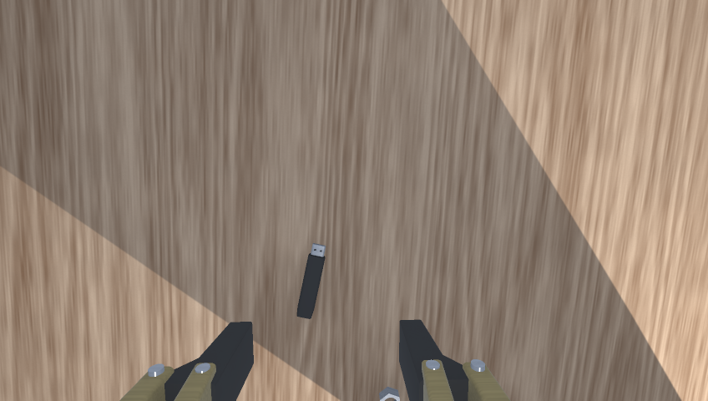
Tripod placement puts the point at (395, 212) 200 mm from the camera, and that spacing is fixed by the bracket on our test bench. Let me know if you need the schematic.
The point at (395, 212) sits 200 mm from the camera.
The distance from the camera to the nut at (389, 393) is 207 mm.
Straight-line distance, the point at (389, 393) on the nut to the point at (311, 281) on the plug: 89 mm.
